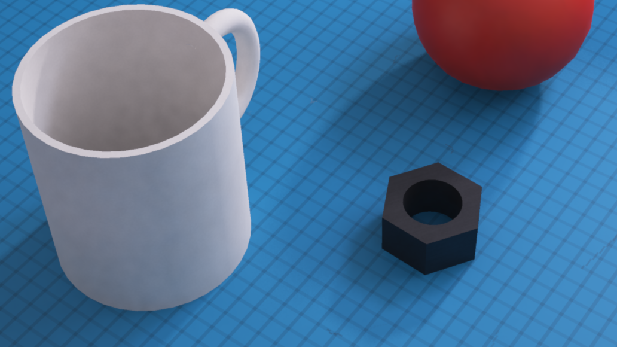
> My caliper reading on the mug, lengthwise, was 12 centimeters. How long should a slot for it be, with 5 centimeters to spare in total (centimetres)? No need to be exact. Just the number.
17
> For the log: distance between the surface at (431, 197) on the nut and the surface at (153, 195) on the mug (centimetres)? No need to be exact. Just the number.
13
